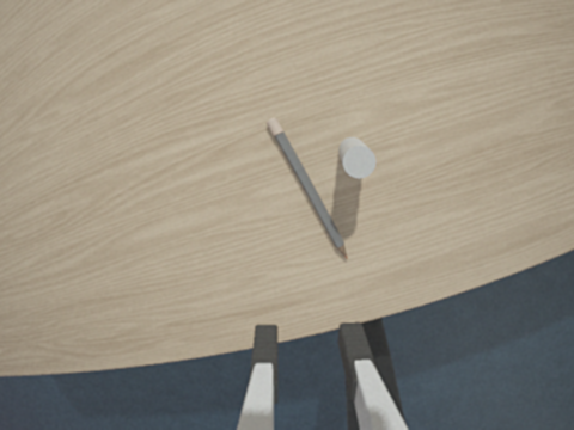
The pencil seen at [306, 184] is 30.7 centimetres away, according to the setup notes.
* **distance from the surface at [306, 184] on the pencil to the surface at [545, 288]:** 120.8 centimetres.
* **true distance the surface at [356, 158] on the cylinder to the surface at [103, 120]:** 23.9 centimetres.
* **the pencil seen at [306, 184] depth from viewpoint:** 30.7 centimetres.
